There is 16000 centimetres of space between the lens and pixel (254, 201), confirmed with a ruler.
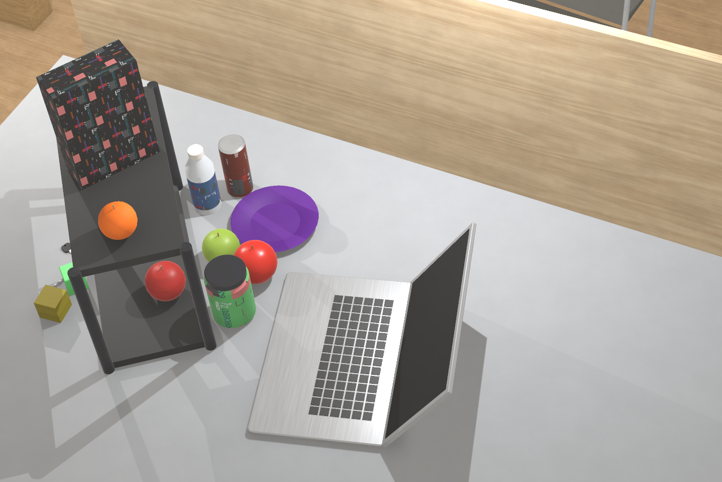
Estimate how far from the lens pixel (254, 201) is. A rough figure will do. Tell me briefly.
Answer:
16000 centimetres can't be right. It looks like about 269 centimetres.
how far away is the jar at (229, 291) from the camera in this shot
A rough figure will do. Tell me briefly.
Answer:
Around 242 centimetres.
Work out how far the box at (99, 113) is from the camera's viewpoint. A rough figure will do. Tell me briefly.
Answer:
That's 228 centimetres.
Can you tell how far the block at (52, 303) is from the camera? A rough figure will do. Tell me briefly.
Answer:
Its depth is about 251 centimetres.
